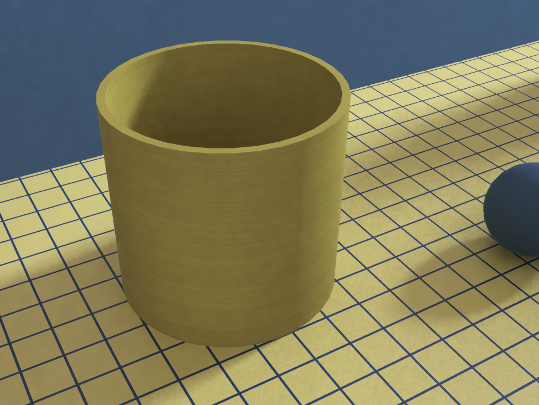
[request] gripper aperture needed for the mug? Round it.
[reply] 3in, roughly.
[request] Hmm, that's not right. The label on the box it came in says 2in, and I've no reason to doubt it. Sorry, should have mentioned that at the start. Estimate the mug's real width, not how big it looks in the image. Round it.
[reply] That's given as 2in.
